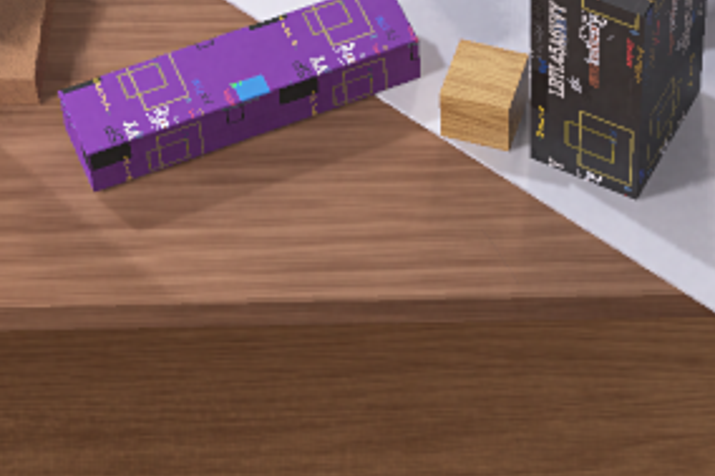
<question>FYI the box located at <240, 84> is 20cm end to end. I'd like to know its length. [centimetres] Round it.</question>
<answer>20cm</answer>
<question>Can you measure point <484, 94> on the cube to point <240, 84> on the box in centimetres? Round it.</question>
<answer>14cm</answer>
